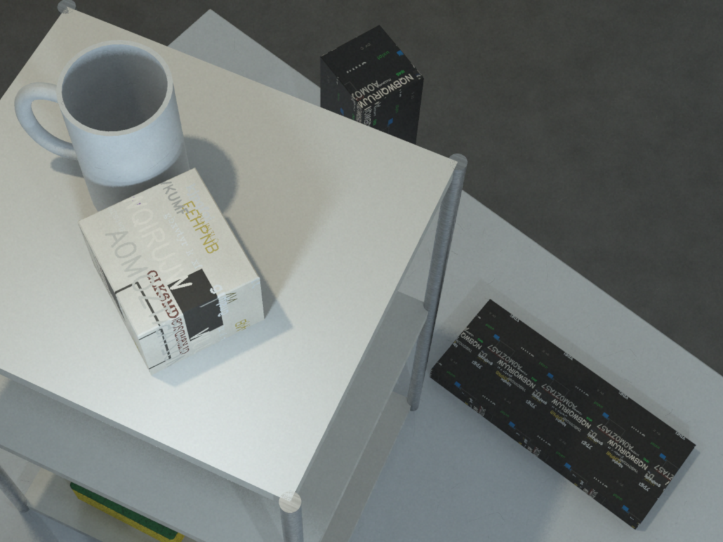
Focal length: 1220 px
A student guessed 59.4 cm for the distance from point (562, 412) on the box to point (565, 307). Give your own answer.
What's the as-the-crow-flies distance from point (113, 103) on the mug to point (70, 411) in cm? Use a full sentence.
The segment joining point (113, 103) on the mug and point (70, 411) has a length of 30 cm.
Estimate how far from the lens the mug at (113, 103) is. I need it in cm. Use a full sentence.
The range from the camera to the mug at (113, 103) is 74.6 cm.
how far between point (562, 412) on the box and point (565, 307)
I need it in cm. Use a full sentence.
The direct distance between point (562, 412) on the box and point (565, 307) works out to 12.6 cm.
